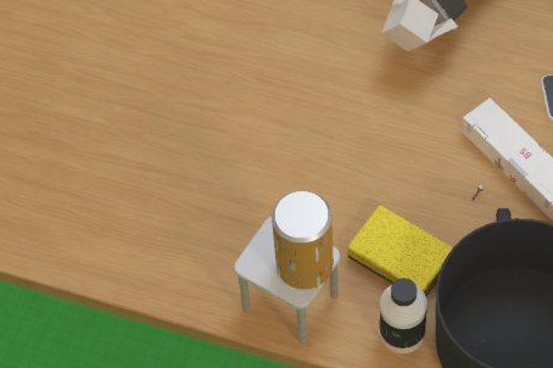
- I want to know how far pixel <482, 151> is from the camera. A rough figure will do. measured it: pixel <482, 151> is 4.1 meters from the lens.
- In camera coordinates, pixel <482, 151> has a depth of 4.1 meters.
